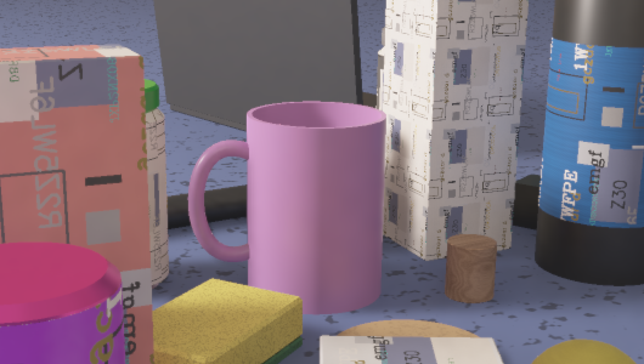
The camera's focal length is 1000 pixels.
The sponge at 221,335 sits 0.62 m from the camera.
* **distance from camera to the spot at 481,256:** 0.768 m
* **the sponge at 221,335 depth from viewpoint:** 0.62 m
